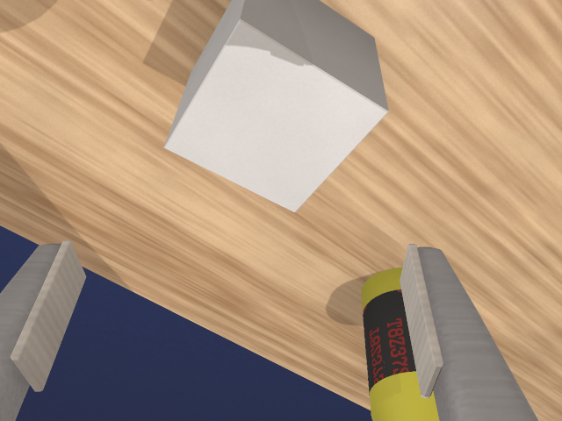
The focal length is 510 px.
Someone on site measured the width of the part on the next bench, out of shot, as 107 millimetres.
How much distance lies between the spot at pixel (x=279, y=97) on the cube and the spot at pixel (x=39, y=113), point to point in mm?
126

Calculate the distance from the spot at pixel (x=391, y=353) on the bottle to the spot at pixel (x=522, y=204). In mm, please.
95

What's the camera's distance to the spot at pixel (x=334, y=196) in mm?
246

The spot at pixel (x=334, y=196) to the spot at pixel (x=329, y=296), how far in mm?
78

